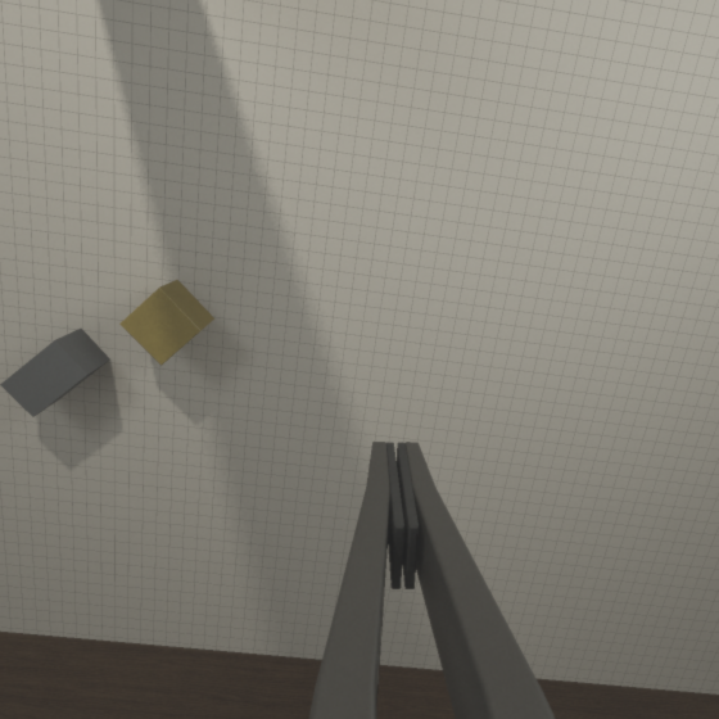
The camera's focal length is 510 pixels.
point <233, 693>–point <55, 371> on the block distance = 58.9 inches
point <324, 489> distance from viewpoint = 19.9 inches
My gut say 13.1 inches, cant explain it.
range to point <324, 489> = 19.9 inches
